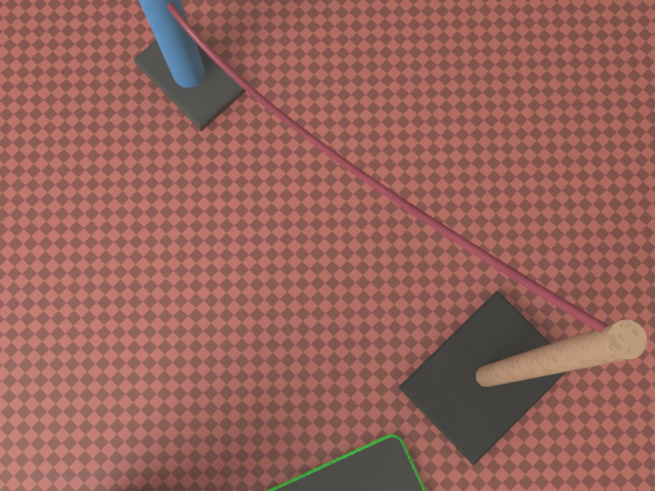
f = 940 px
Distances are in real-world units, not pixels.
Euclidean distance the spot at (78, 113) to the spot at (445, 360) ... 38.3 centimetres
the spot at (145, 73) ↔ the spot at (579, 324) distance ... 43.1 centimetres
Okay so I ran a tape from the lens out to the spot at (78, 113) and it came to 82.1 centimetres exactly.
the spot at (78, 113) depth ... 82.1 centimetres
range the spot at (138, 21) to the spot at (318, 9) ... 16.1 centimetres
